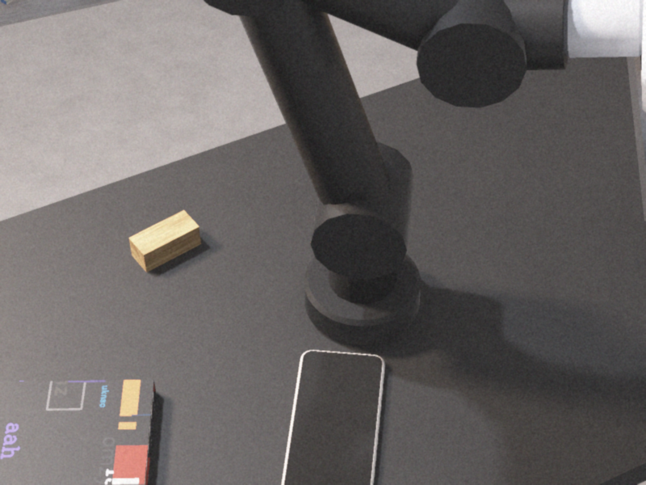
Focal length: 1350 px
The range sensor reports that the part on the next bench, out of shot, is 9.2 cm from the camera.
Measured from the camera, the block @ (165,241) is 128.3 cm away.
